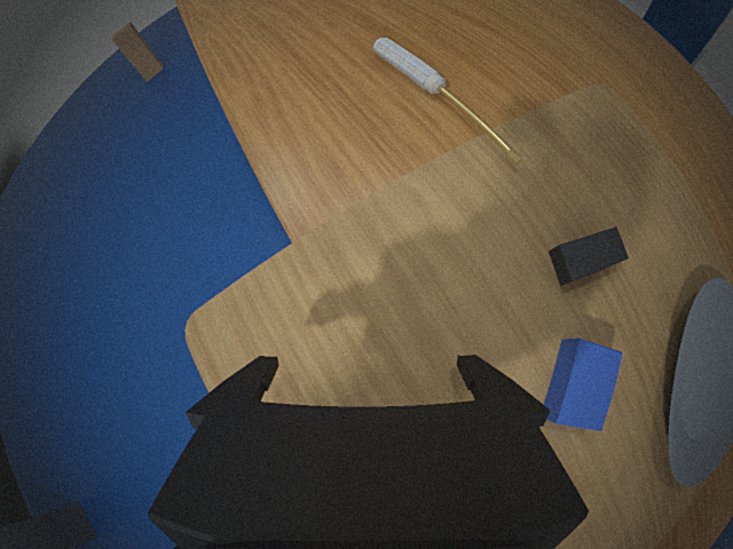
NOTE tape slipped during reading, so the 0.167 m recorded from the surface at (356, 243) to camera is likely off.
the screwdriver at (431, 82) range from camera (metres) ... 0.175
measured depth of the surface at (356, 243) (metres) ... 0.166
